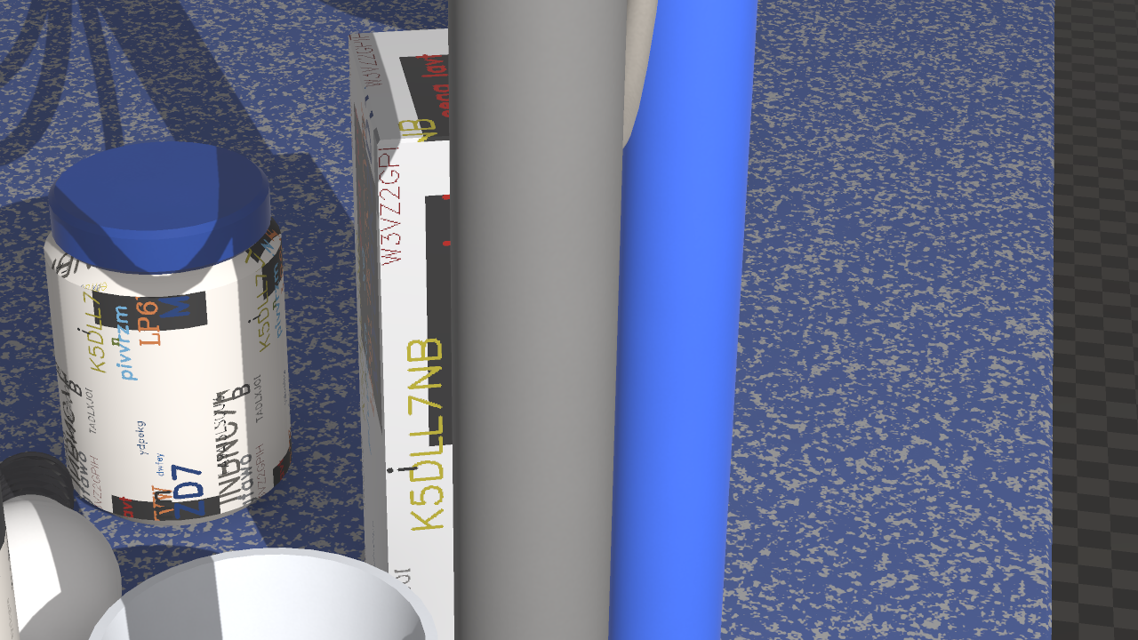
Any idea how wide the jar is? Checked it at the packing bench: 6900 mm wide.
I think there's been a mix-up: it looks like 72 mm, not 6900 mm.
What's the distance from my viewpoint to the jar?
710 mm
